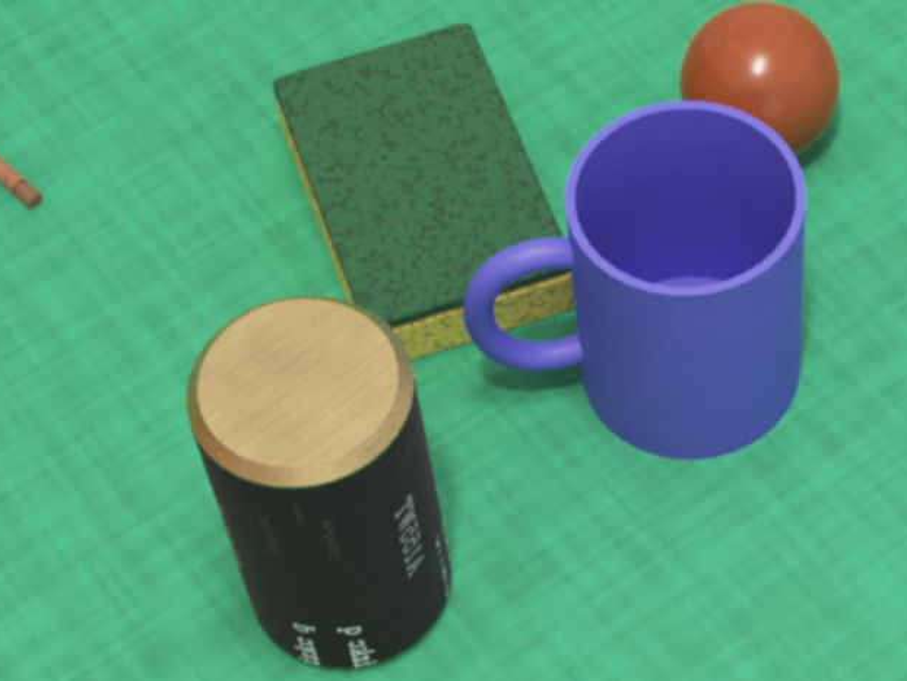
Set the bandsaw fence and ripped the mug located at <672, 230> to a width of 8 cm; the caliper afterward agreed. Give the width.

8 cm wide.

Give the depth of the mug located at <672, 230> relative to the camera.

The camera is 80 cm from the mug located at <672, 230>.

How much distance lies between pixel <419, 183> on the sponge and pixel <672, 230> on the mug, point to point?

I get 8 cm.

